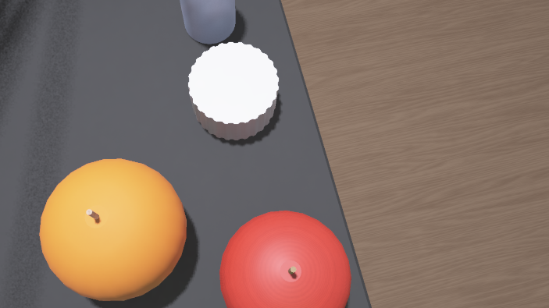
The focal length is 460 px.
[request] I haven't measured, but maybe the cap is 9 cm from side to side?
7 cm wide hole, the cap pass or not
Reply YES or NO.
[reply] YES
